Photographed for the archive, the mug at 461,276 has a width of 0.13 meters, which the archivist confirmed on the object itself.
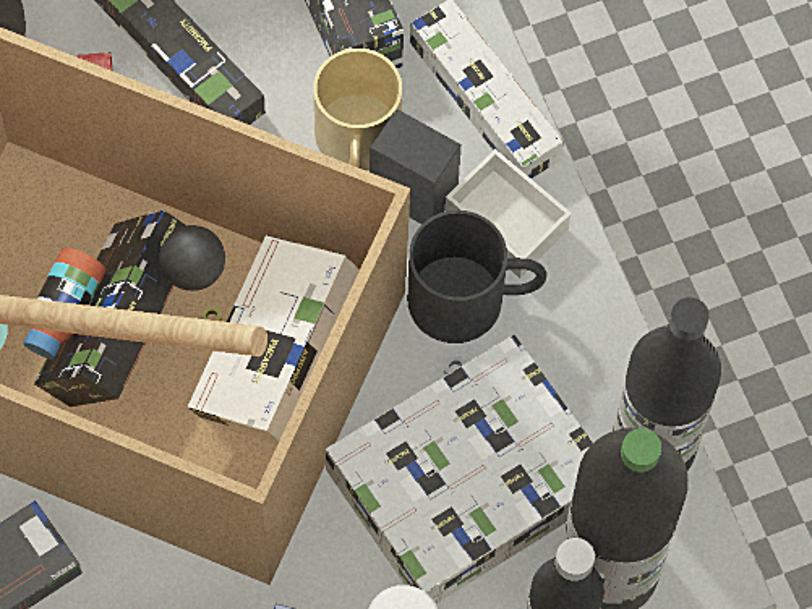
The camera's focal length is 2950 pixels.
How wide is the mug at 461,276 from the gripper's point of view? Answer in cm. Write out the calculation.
Real size = 13.0 cm, as given
No estimate is needed, so the answer is 13.0 cm.
